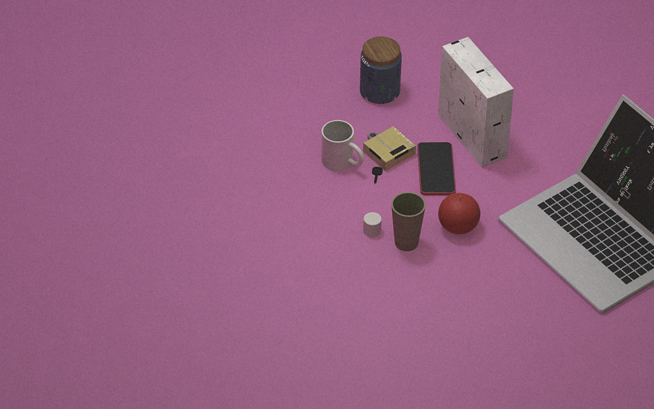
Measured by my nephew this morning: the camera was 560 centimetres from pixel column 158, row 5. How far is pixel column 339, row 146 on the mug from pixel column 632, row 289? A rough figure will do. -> A straight line from pixel column 339, row 146 on the mug to pixel column 632, row 289 would be 74 centimetres long.
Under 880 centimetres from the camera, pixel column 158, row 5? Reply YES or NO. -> YES
